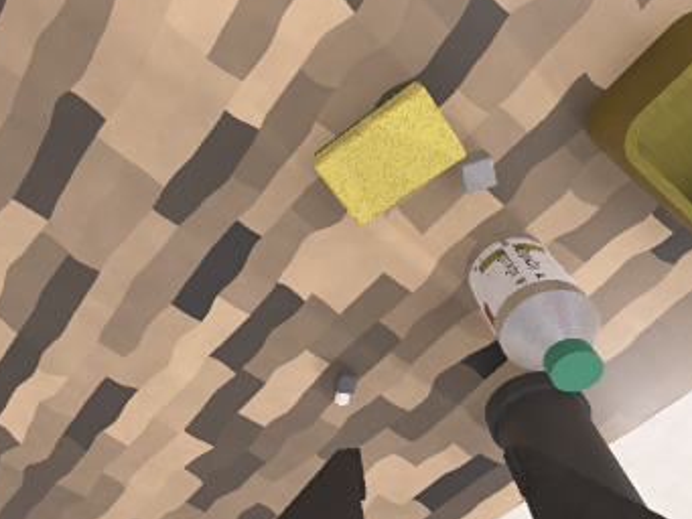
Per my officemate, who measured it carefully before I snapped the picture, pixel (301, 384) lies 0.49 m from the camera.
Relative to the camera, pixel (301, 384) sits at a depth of 0.49 m.
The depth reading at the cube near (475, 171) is 0.38 m.
